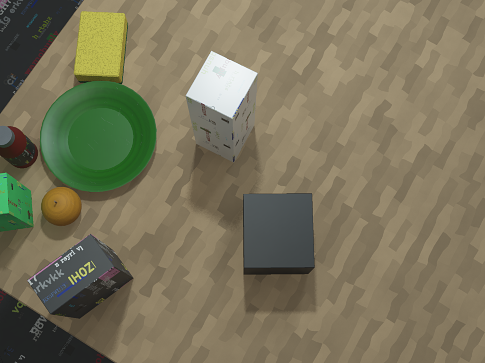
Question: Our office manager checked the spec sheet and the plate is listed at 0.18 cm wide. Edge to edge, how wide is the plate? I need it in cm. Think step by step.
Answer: 0.18 cm can't be right, so I'll go by the picture.
Depth ≈ 104.2 cm
Edge pixels: (40, 136), (156, 136)
Apparent span = 156 − 40 = 116 px
Focal length ≈ 660 px
Physical span = depth × apparent span / focal length = 104.2 × 116 / 660 = 18.3 cm
